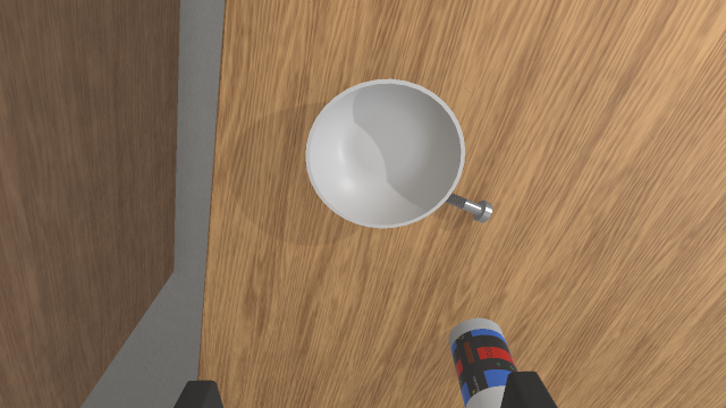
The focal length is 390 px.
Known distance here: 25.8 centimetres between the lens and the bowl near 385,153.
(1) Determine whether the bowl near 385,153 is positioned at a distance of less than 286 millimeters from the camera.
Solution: yep
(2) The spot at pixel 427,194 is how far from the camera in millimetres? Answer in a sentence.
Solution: It's 257 millimeters away.
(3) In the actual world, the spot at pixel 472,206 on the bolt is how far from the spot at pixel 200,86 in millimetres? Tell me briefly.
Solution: 673 millimeters
